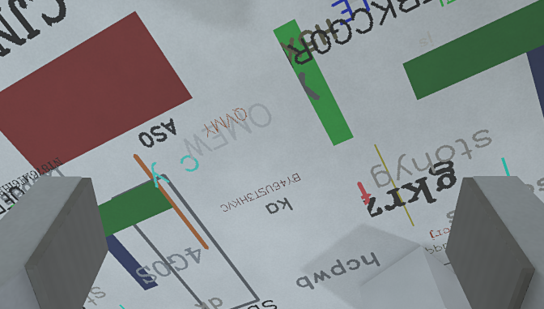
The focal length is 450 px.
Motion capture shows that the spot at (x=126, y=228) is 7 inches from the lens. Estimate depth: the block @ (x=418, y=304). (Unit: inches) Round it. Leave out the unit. 6
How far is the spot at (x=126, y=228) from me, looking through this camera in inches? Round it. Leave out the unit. 7
